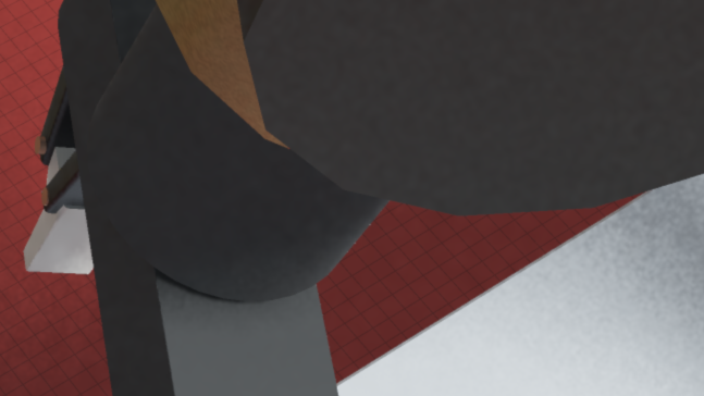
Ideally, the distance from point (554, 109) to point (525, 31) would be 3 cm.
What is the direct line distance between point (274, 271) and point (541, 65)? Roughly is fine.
approx. 12 cm
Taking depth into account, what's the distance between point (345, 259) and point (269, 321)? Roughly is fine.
approx. 137 cm
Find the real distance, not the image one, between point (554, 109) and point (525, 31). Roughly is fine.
approx. 2 cm
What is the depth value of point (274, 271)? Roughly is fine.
approx. 46 cm
